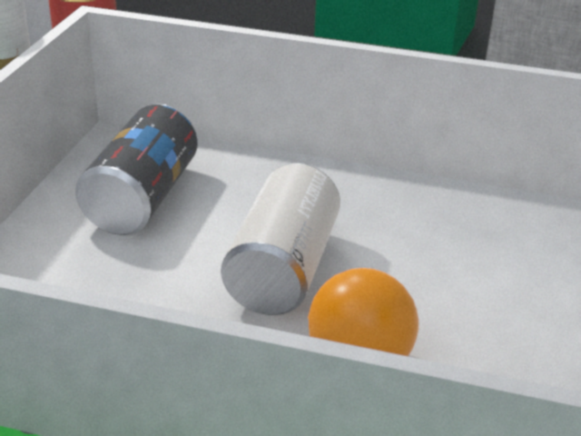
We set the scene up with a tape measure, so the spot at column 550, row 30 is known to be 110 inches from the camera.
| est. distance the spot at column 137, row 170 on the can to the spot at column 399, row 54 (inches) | 10 |
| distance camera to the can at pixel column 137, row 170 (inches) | 28 |
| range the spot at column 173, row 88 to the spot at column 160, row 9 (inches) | 104 |
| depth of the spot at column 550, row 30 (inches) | 110 |
